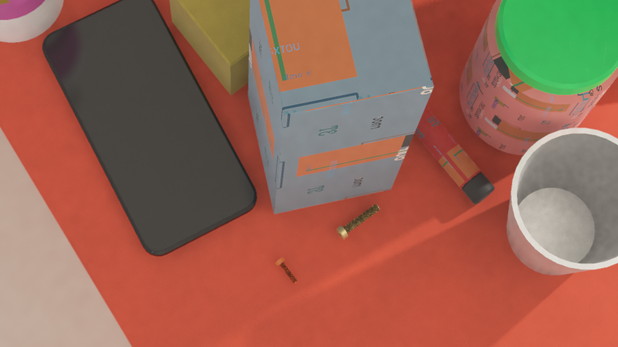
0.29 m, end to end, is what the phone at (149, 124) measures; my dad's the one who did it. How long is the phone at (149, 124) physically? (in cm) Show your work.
Actual span = 29.0 cm (as stated)
So the length is 29.0 cm.
